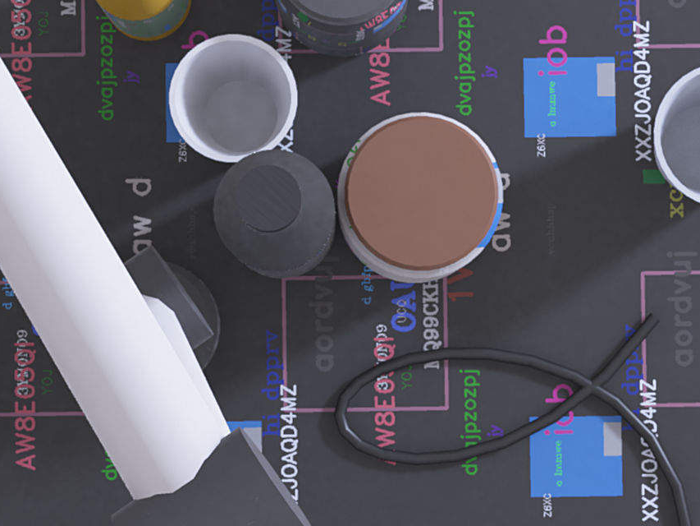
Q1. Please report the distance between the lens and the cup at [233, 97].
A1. 130.7 cm

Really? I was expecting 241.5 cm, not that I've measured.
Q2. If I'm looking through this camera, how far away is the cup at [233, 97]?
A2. 130.7 cm

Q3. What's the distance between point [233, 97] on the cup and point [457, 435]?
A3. 22.3 cm

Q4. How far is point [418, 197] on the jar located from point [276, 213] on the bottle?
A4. 13.3 cm

